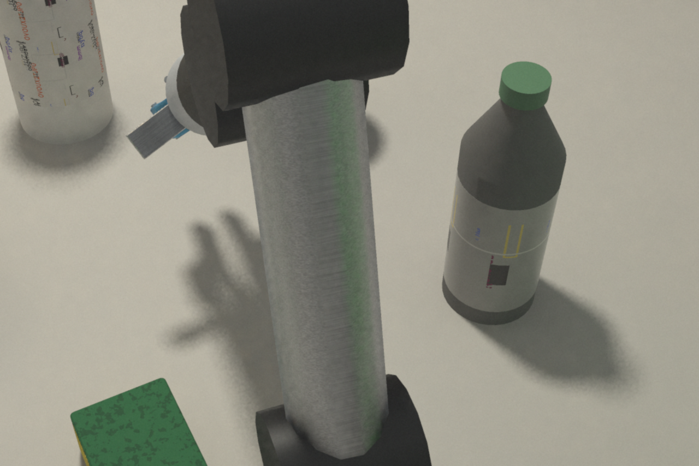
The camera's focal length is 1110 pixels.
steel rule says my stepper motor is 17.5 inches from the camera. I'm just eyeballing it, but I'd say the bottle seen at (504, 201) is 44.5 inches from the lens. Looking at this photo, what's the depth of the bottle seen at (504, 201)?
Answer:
27.1 inches
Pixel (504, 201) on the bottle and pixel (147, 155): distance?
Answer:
8.9 inches
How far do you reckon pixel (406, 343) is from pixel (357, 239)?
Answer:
11.9 inches
